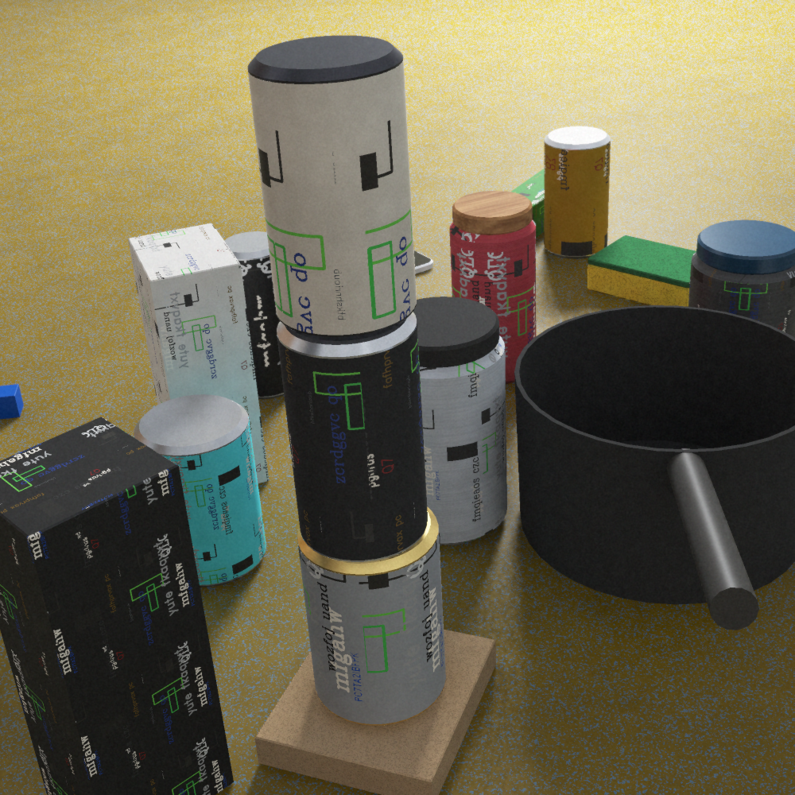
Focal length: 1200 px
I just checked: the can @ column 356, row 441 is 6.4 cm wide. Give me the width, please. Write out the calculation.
Actual size ~ 6.4 cm (as stated)
No estimate is needed, so the answer is 6.4 cm.
